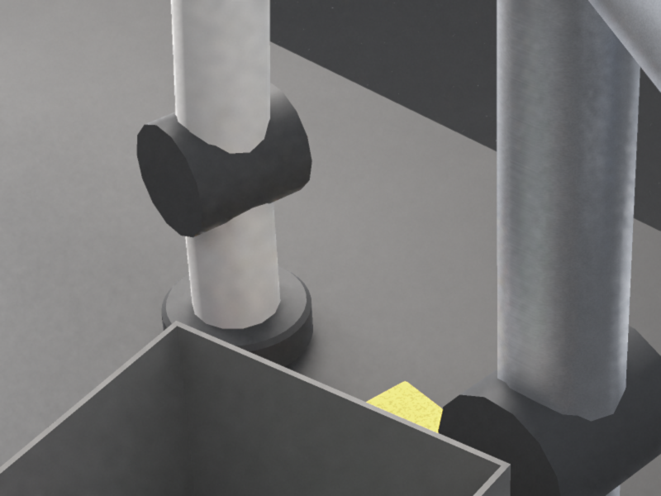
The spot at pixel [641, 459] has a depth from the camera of 139 cm.
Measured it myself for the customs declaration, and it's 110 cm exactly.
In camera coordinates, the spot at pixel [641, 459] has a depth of 110 cm.
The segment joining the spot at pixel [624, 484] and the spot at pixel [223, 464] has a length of 25 cm.
